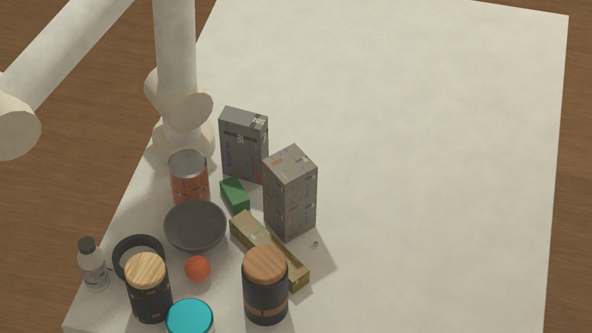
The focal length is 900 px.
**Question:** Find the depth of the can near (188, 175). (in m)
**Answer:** 1.67 m

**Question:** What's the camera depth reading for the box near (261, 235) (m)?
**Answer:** 1.67 m

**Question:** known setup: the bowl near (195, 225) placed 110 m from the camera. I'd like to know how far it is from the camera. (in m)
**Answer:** It looks closer to 1.73 m, so I'd double-check that 110 m.

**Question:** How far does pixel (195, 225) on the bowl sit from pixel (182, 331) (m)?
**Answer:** 0.25 m

